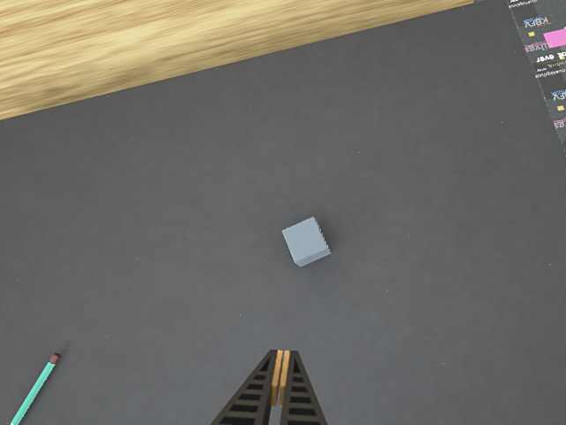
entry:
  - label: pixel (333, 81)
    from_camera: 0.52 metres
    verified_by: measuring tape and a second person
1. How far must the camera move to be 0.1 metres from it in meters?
0.42 metres
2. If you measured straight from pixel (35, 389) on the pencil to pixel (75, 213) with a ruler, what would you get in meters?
0.23 metres
